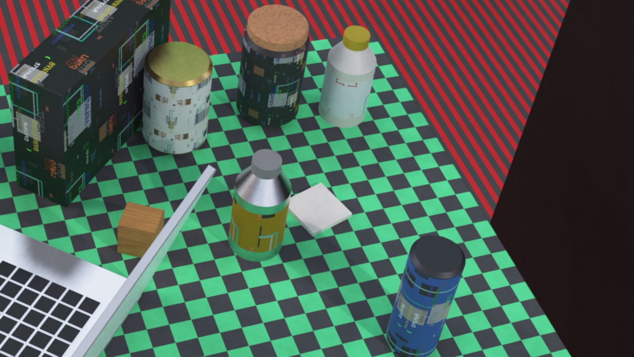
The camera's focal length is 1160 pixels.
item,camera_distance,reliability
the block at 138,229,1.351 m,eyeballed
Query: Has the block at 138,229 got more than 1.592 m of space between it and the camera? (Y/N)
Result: N
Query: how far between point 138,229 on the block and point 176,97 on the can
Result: Around 0.159 m, point to point.
